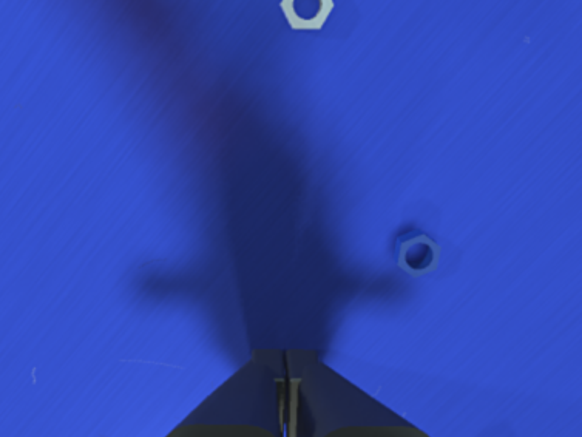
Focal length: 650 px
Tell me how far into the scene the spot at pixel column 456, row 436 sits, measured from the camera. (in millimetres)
Maybe 176 mm.

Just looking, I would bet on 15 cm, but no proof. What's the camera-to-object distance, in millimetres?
Its depth is about 176 mm.

